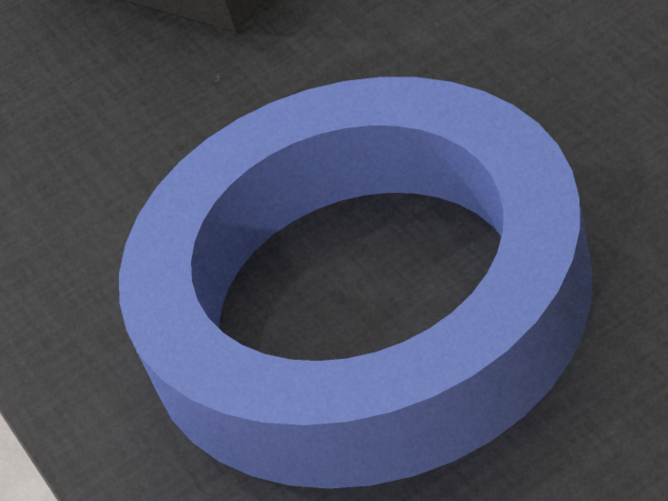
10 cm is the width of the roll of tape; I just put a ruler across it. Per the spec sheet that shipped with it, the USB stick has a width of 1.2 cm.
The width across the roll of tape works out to 10 cm.
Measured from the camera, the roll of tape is 35.4 cm away.
